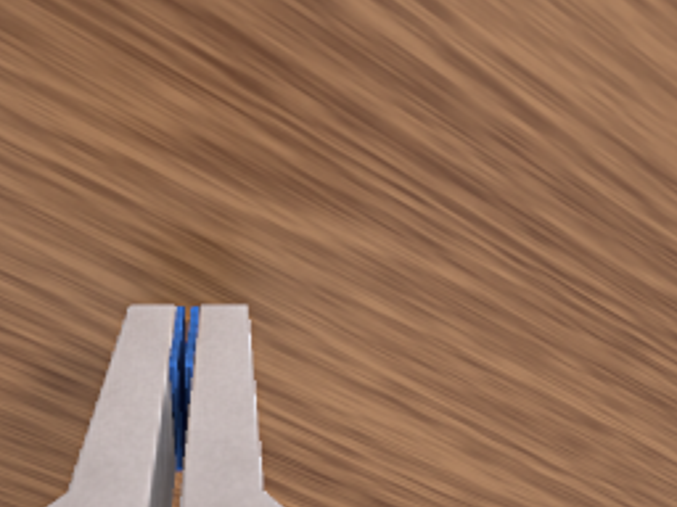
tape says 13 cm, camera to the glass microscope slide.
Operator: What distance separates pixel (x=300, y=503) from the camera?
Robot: approximately 16.3 cm
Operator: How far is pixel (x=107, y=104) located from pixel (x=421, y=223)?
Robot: approximately 5.9 cm
